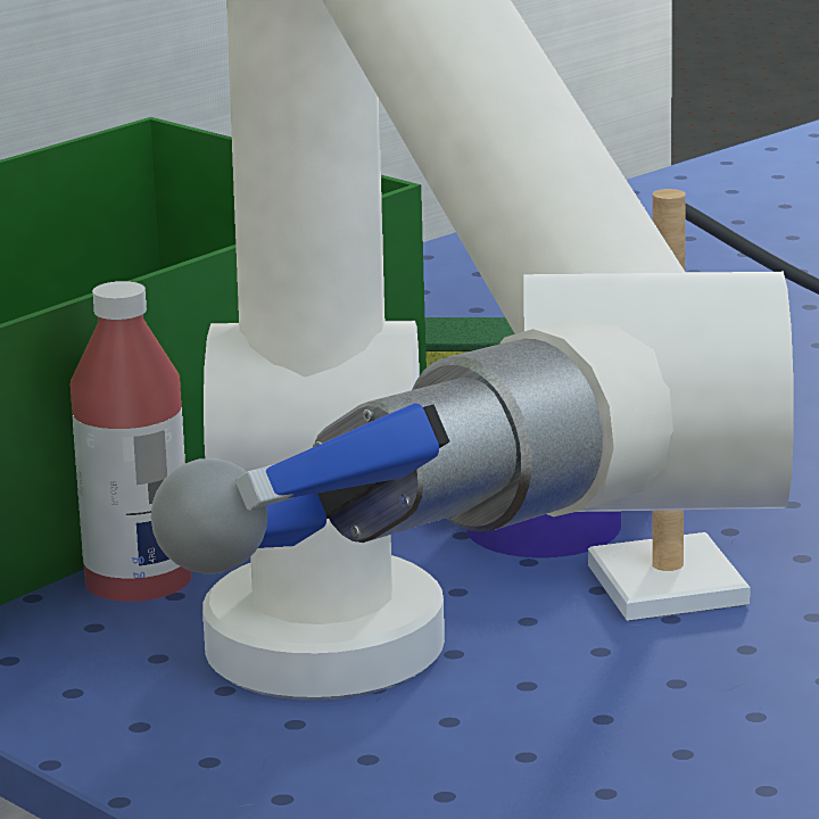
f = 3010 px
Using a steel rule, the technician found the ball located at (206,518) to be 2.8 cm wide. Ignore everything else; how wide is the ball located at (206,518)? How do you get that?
Real size = 2.8 cm, as given
Answer: 2.8 cm
